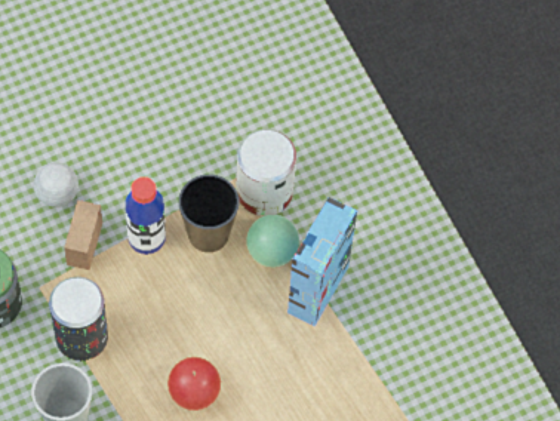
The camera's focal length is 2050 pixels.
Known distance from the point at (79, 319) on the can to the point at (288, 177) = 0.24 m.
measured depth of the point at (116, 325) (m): 1.9
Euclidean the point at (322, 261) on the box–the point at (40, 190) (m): 0.3
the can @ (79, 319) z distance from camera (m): 1.8
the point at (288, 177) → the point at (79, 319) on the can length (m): 0.24
